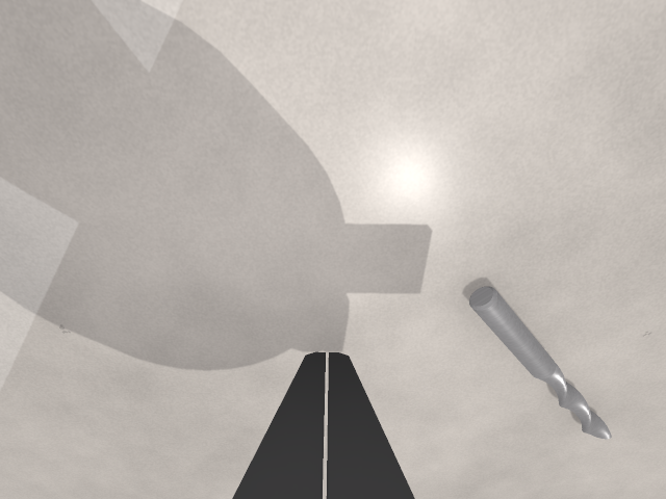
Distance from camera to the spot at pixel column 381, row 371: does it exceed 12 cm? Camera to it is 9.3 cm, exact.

no

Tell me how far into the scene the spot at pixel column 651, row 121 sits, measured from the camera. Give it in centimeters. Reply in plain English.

The depth is 6.1 cm.

